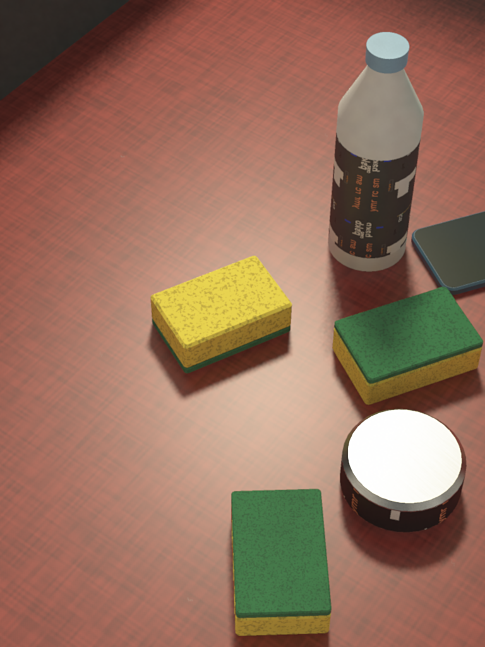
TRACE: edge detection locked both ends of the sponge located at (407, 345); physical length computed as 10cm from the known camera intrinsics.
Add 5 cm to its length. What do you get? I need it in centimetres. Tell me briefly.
Going by the figure you gave, it's 15 cm.
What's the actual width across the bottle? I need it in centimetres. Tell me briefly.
6.2 cm wide.
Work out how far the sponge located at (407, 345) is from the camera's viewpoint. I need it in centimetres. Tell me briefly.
It's 101.5 cm away.
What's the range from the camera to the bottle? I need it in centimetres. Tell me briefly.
It's 101.6 cm away.
